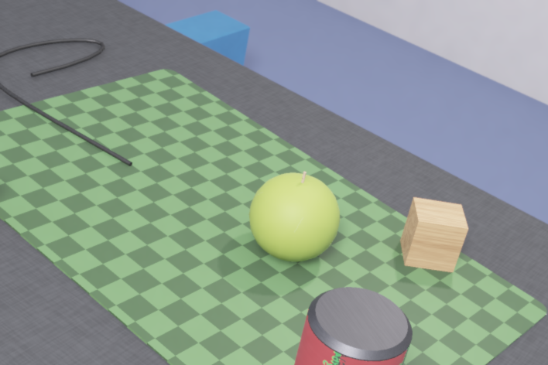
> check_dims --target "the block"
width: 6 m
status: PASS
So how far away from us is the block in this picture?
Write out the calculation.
6 m can't be right, so I'll go by the picture.
Actual size ≈ 5.7 cm
Opposite edges: (403, 230), (464, 239)
Apparent size = √((464 − 403)² + (239 − 230)²) = 62 px
Focal length ≈ 920 px
Depth = focal length × actual size ÷ apparent size = 920 × 5.7 ÷ 62 = 84.6 cm
